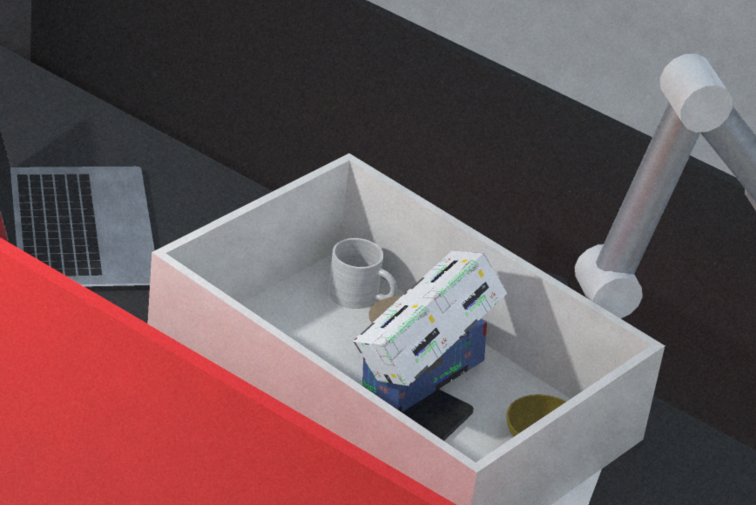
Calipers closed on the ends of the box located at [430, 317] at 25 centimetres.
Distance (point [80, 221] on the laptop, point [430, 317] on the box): 72 centimetres
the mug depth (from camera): 370 centimetres
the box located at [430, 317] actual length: 25 centimetres
